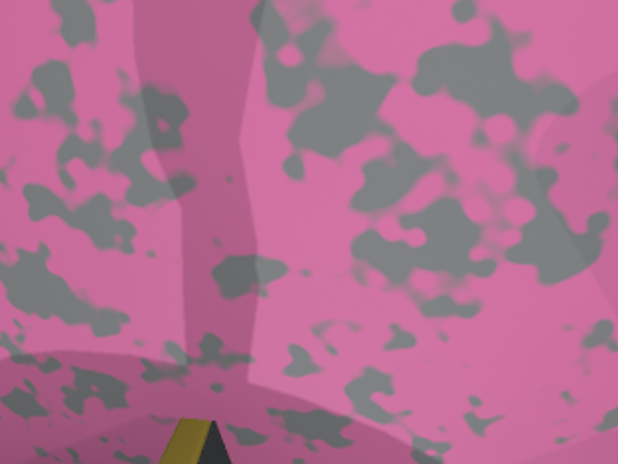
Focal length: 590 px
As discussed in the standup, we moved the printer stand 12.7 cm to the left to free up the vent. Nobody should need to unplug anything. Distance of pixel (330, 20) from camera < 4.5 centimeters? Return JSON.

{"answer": false}

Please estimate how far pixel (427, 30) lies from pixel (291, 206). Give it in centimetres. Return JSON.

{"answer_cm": 3}

